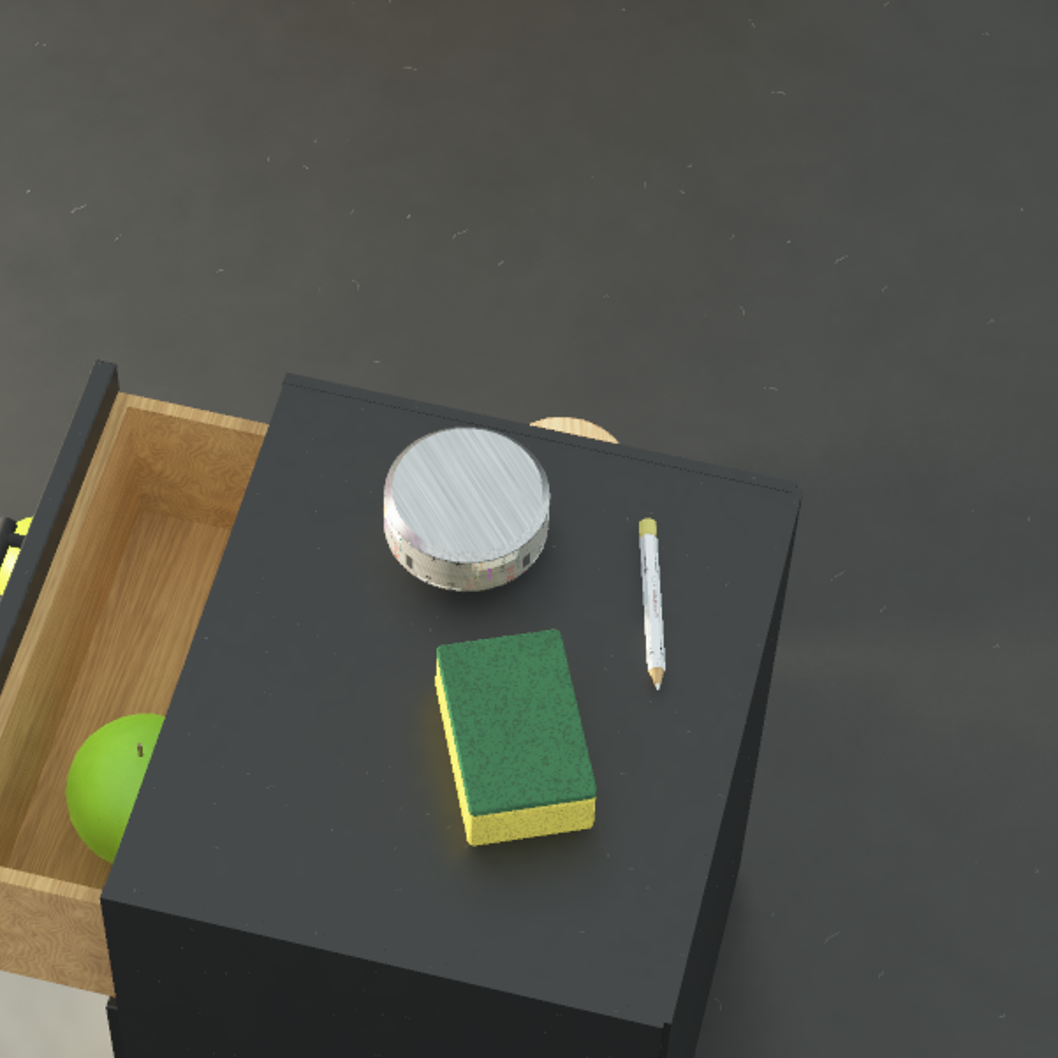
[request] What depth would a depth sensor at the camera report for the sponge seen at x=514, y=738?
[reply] 1.67 meters, roughly.
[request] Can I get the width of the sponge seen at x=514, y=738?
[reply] Close to 0.07 meters.
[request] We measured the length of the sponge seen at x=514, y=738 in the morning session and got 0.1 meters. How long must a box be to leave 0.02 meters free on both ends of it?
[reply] That would be 0.14 meters.
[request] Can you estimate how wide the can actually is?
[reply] 0.08 meters wide.
